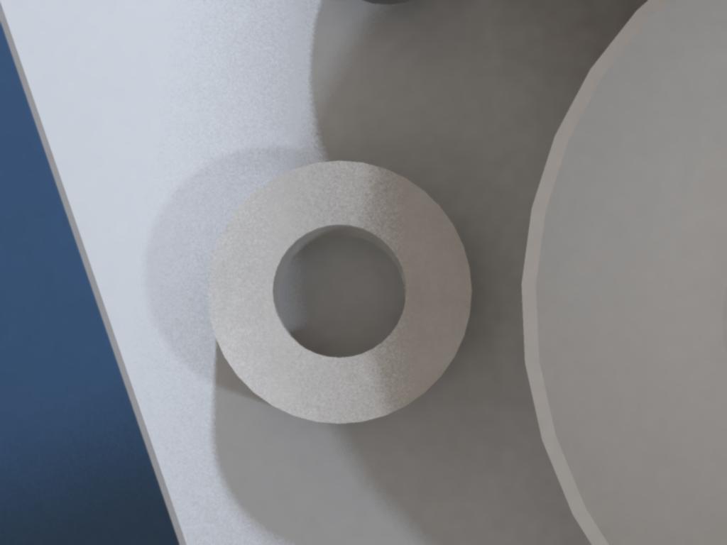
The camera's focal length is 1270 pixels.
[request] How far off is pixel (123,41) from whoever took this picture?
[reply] 331 mm
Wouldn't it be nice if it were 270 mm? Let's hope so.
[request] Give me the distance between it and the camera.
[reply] 331 mm
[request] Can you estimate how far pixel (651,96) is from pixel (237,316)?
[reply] 110 mm
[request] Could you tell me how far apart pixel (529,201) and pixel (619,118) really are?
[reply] 42 mm
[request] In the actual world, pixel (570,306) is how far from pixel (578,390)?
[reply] 19 mm
